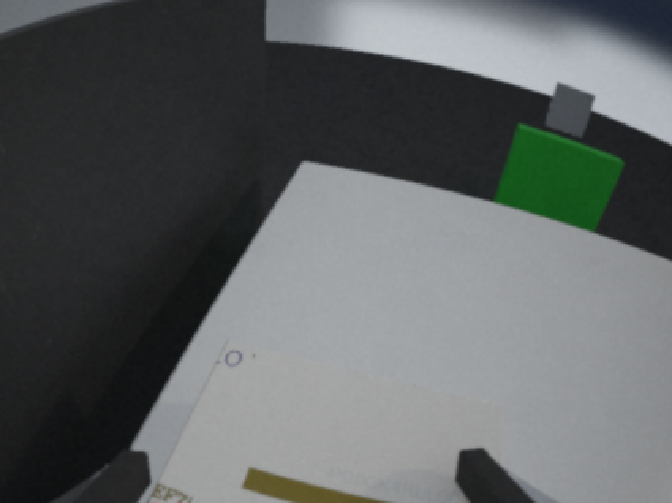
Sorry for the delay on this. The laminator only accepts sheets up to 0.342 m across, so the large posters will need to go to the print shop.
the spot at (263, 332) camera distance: 0.18 m
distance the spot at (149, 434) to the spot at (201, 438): 0.051 m
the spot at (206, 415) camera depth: 0.105 m
